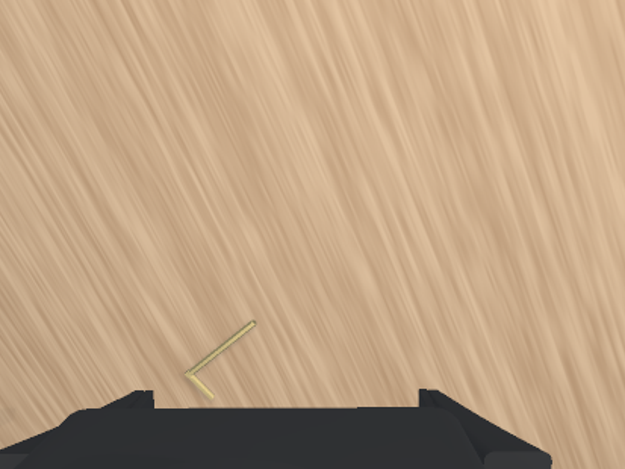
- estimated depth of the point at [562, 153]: 25 centimetres
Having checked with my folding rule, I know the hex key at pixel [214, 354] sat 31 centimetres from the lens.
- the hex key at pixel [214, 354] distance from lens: 31 centimetres
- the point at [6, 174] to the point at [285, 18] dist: 16 centimetres
